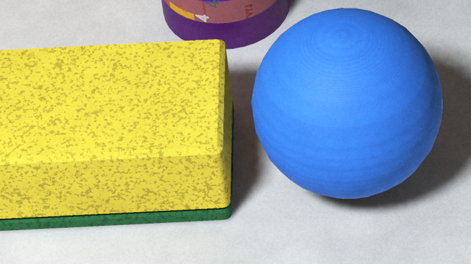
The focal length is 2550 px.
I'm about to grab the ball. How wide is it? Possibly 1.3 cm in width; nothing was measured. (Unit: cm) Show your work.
Distance from the camera ~ 95.6 cm
Endpoints: (263, 145), (432, 60)
Span in the image = sqrt((432 - 263)**2 + (145 - 60)**2) = 189 px
Real span = distance from the camera * span in the image / focal length = 95.6 * 189 / 2550 = 7.1 cm
